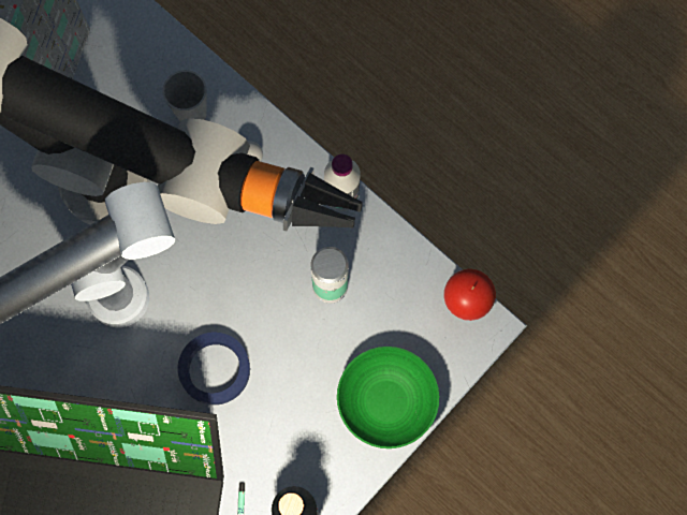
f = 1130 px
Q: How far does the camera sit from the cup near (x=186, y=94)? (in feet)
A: 5.8 ft
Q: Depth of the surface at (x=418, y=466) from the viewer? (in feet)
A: 8.4 ft
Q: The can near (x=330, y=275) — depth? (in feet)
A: 5.2 ft
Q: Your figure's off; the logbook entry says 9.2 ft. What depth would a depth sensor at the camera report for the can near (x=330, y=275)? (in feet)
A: 9.2 ft
